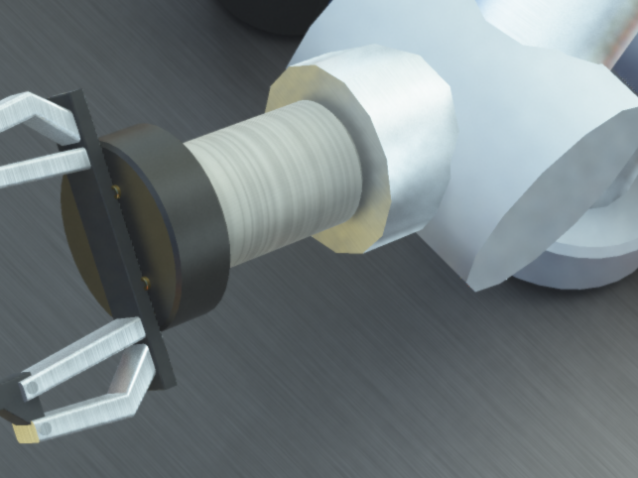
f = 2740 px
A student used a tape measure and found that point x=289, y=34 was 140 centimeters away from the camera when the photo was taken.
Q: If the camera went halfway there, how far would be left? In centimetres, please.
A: 70
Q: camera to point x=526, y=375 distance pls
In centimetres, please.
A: 132
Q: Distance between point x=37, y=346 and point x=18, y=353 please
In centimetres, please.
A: 1
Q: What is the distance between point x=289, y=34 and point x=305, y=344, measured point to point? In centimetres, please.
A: 18.7
